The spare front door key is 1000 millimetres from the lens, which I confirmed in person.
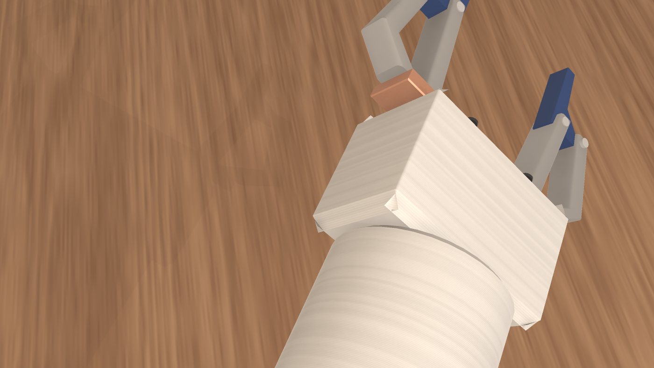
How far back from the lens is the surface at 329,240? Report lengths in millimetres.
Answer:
534 millimetres
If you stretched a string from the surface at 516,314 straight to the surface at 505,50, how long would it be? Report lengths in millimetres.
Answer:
396 millimetres
